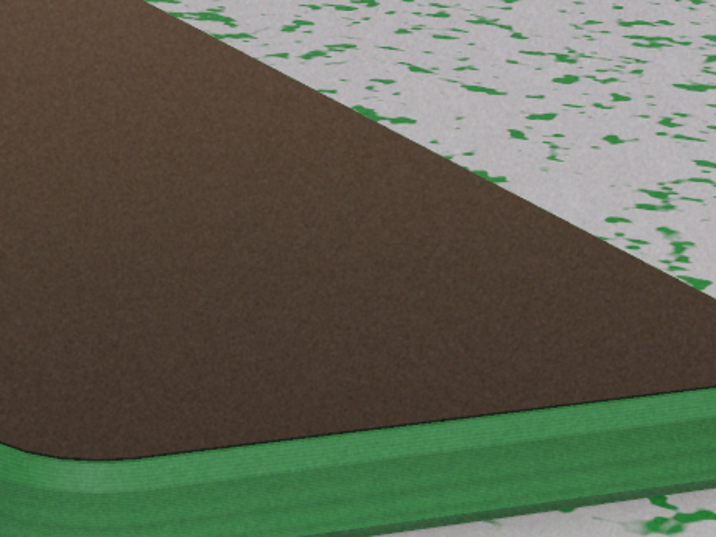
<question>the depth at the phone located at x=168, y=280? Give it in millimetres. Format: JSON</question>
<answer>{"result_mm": 229}</answer>
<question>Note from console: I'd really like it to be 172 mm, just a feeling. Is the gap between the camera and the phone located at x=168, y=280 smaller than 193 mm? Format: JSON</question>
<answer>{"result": false}</answer>
